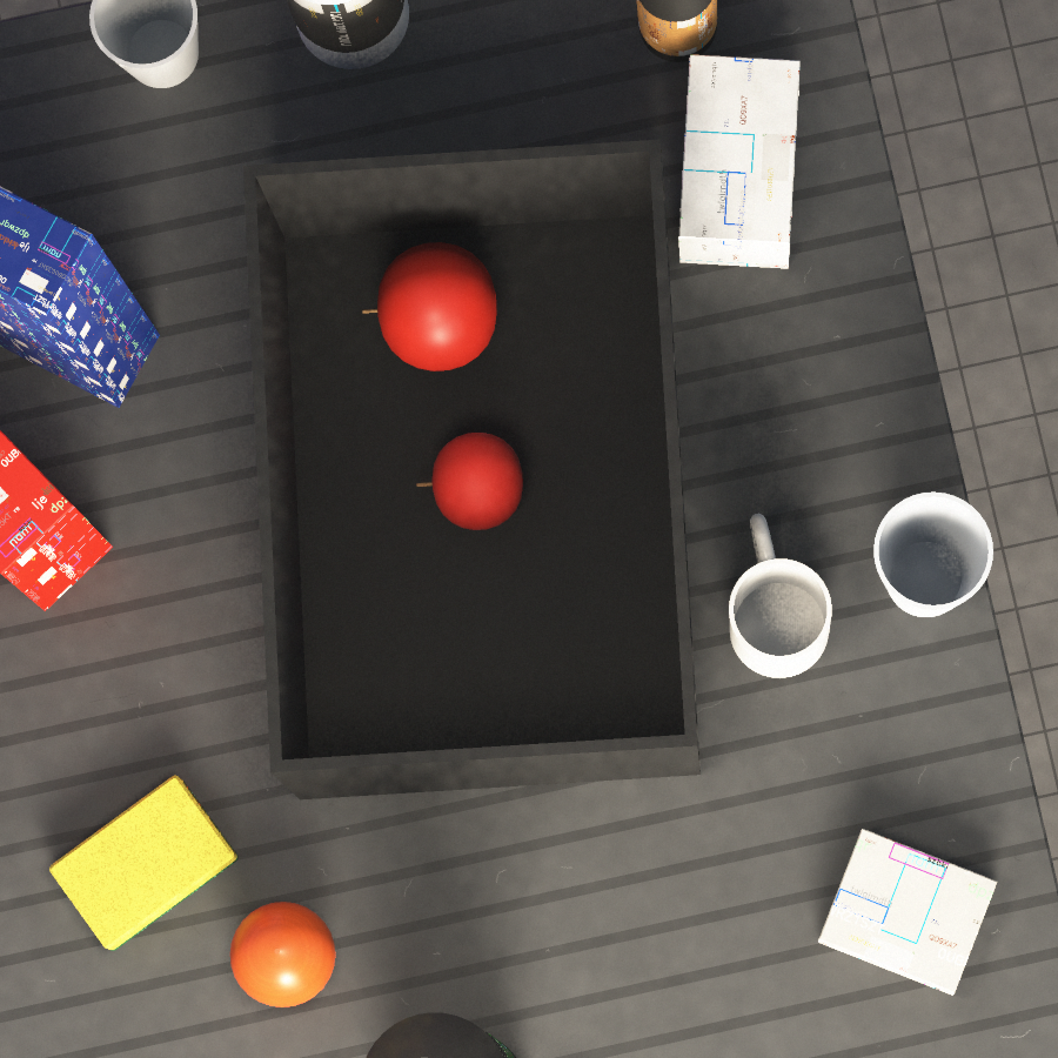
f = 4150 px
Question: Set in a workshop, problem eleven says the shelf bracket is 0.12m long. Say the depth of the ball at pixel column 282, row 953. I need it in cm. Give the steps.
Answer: Actual span: about 6.6 cm
Opposite edges: (245, 918), (319, 992)
Apparent span = sqrt((319 - 245)^2 + (992 - 918)^2) = 105 px
Distance = focal length * actual span / apparent span = 4150 * 6.6 / 105 = 260.9 cm
